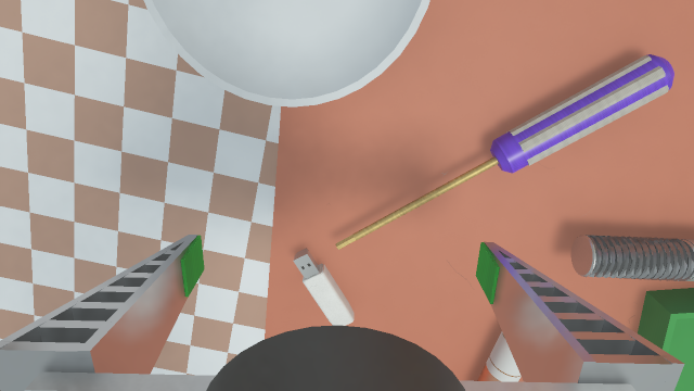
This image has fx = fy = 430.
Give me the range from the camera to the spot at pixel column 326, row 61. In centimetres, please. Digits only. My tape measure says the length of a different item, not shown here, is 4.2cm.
17.4
